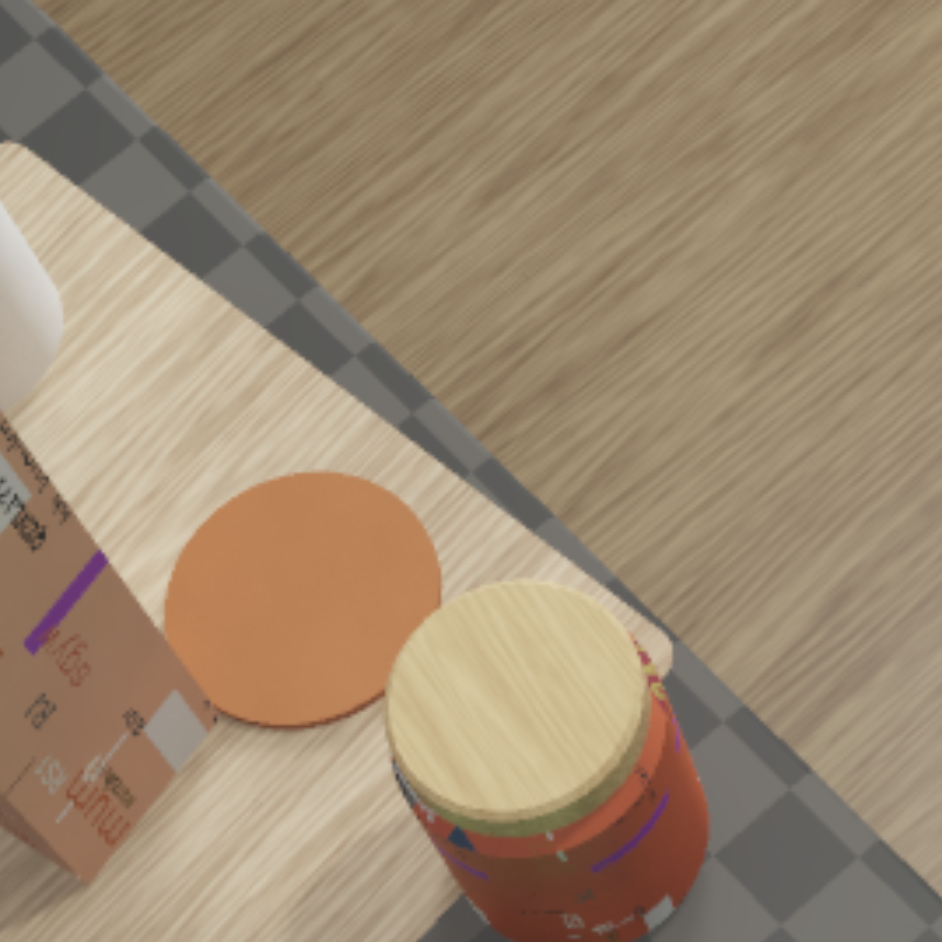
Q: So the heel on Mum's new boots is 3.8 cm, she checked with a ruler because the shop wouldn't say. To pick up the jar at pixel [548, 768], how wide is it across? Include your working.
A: Depth: about 79.1 cm
Opposite edges: (424, 829), (665, 708)
Size in pixels = sqrt((665 - 424)^2 + (829 - 708)^2) = 270 px
Focal length: about 3010 px
True size = depth * size in pixels / focal length = 79.1 * 270 / 3010 = 7.1 cm
